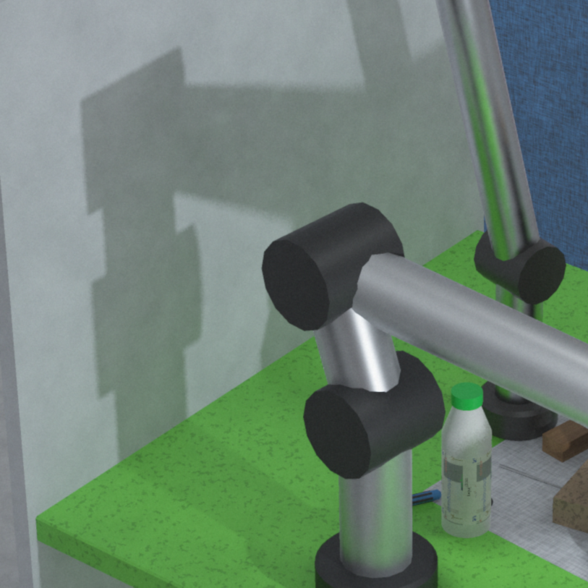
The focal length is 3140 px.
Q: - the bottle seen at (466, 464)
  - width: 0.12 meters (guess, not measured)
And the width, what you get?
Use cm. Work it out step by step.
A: Depth ≈ 298.8 cm
Endpoints: (441, 460), (491, 460)
Size in pixels = 491 − 441 = 50 px
Actual size = depth × size in pixels / focal length = 298.8 × 50 / 3140 = 4.8 cm
